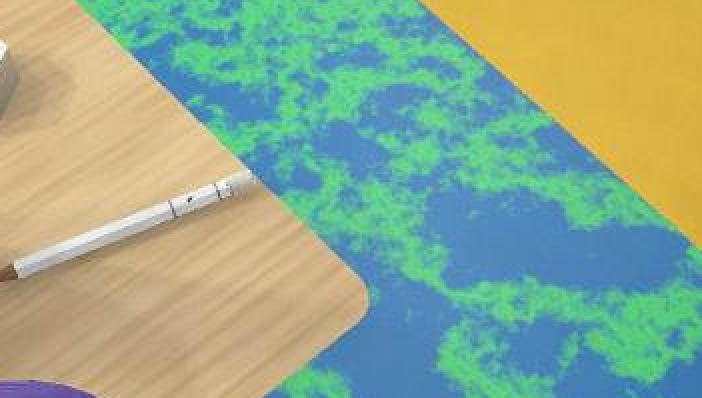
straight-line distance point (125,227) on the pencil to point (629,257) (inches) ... 7.3
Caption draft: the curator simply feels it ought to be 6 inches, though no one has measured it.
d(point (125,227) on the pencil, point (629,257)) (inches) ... 7.3
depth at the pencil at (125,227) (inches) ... 12.7
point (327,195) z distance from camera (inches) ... 13.6
